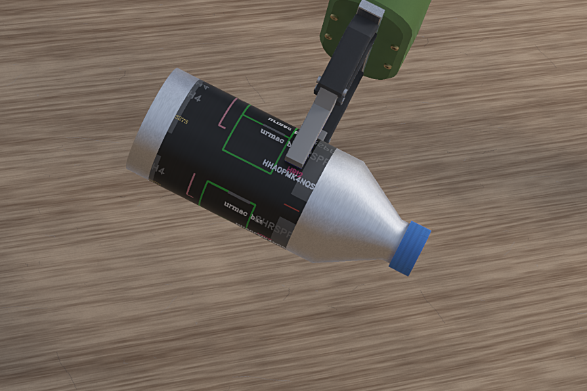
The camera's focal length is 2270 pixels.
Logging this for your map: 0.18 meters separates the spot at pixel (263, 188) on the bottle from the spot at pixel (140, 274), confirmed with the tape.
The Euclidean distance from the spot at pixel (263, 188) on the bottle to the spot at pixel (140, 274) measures 0.18 meters.
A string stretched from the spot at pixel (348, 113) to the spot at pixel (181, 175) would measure 0.37 meters.
